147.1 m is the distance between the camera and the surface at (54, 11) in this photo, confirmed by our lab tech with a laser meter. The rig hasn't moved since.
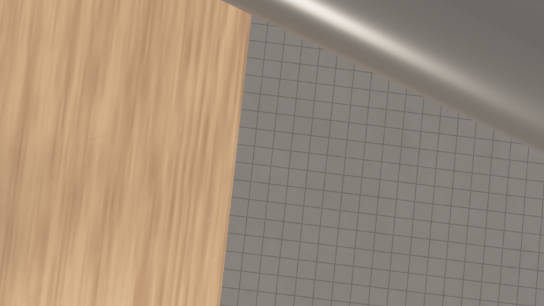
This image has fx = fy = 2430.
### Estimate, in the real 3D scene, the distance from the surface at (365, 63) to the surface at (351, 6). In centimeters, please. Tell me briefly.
Roughly 3.2 cm.

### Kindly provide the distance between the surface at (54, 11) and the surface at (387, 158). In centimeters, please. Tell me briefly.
My estimate is 78.6 cm.

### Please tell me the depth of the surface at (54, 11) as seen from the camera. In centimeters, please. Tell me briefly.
That 147.1 m doesn't fit this picture. I'd estimate 147.1 cm.

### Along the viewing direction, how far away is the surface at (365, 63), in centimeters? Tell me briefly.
Looks like 83.9 cm.

